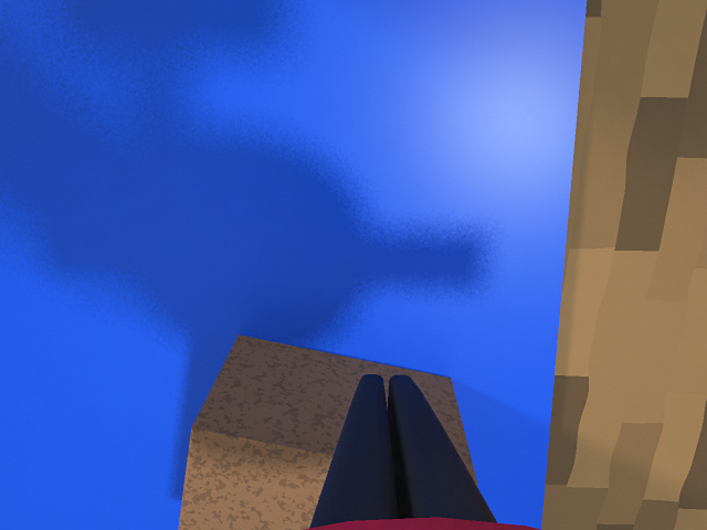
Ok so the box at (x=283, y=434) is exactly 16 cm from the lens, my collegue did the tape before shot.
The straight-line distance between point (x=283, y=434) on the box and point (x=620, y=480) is 15.7 cm.
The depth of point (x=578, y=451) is 22.6 cm.
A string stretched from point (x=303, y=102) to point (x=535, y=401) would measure 14.3 cm.
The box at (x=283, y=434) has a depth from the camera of 16 cm.
